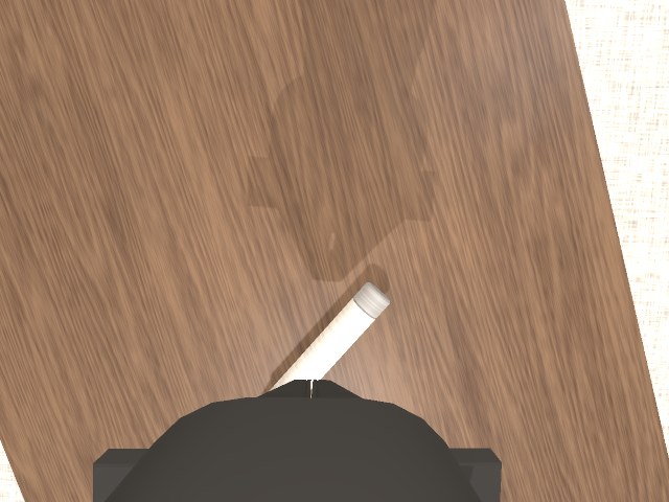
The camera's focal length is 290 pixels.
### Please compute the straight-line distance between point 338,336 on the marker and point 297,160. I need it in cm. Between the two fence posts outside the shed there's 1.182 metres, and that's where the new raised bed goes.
10.7

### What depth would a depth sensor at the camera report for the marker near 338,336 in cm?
16.6

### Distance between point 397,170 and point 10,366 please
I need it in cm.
28.6

